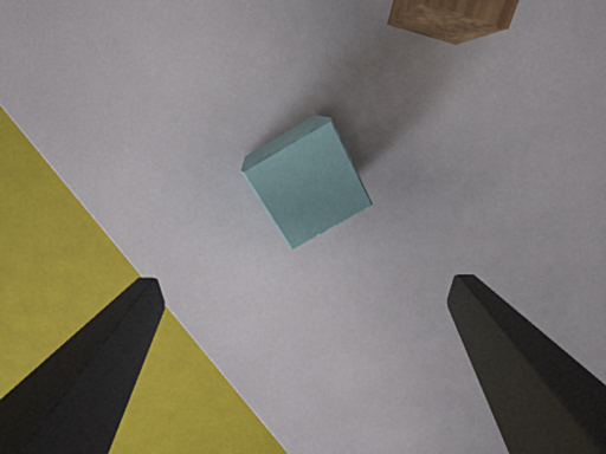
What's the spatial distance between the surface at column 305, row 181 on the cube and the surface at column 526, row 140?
152 mm

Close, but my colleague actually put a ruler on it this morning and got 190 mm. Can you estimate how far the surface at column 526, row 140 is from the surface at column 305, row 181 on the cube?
190 mm

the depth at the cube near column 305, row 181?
184 mm

